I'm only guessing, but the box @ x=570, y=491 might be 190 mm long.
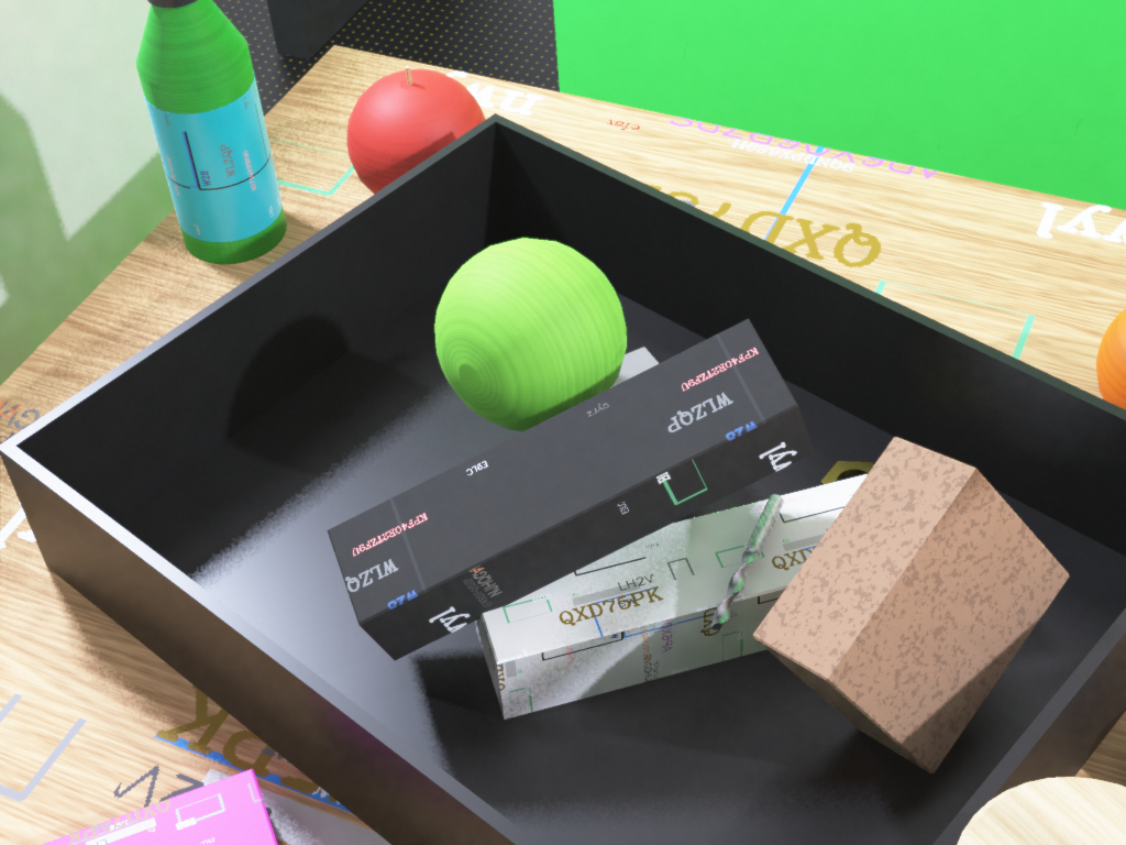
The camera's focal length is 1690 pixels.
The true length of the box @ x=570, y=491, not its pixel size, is 183 mm.
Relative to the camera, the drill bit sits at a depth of 667 mm.
